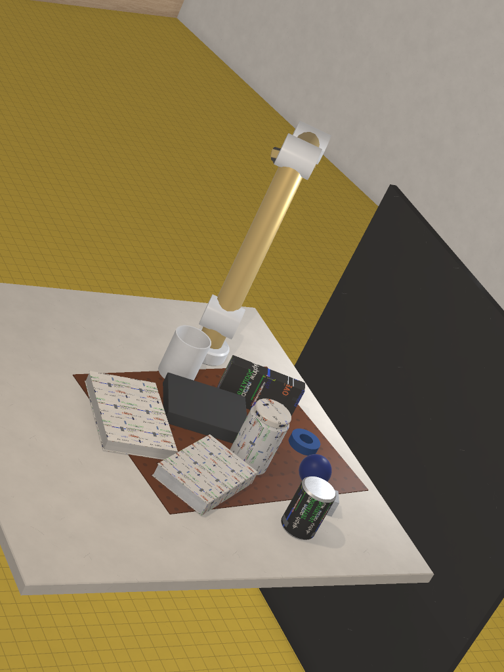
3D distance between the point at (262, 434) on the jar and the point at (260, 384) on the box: 0.24 metres
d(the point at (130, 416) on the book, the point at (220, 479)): 0.23 metres
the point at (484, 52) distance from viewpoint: 5.85 metres
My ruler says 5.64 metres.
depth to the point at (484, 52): 5.64 metres
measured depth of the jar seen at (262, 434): 2.85 metres
